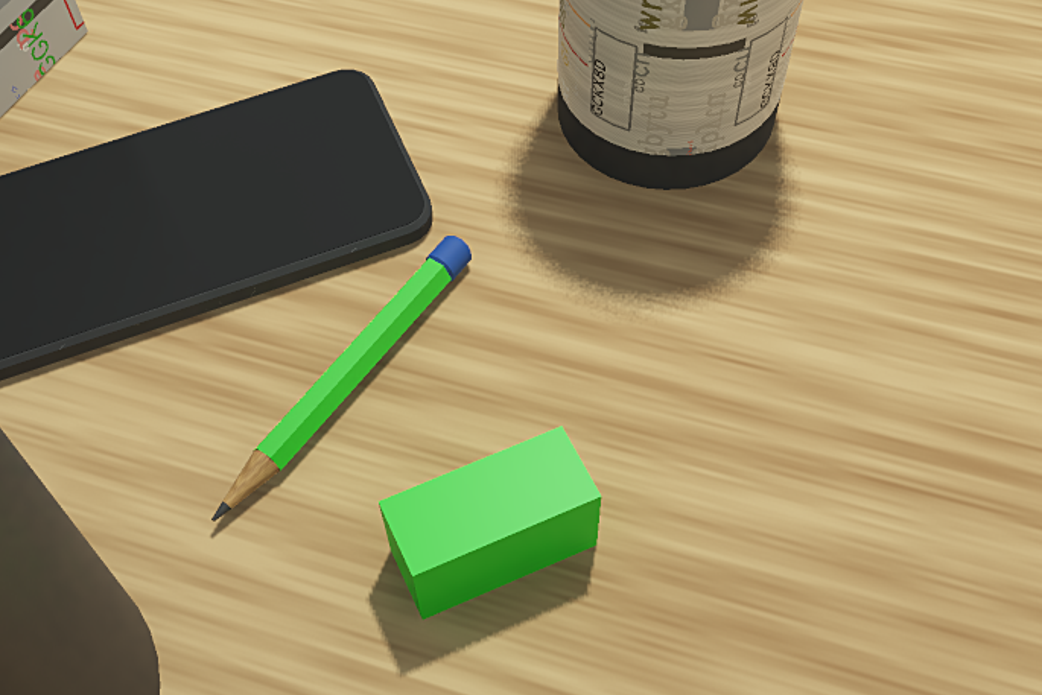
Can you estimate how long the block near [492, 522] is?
Approximately 0.051 meters

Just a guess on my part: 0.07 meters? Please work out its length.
Approximately 0.051 meters

